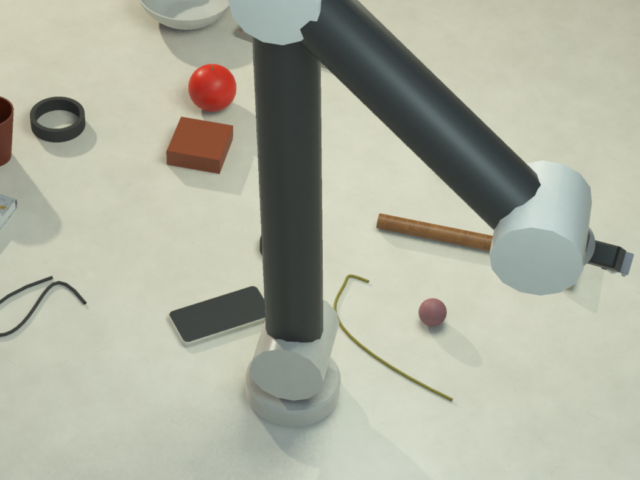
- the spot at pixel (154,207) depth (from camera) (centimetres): 261
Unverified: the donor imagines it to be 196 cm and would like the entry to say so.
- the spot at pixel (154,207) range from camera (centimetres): 261
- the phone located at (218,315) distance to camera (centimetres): 244
